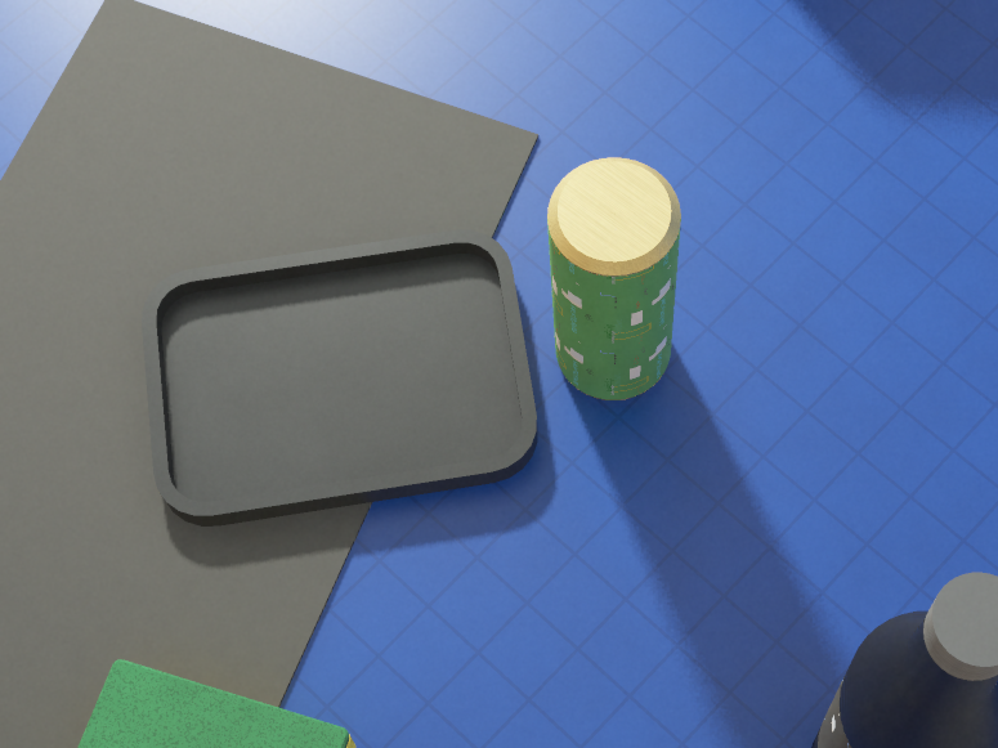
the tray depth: 84.3 cm
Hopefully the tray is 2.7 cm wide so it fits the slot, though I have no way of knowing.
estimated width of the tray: 17 cm
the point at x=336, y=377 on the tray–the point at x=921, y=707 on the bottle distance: 34.2 cm
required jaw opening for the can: 5 cm
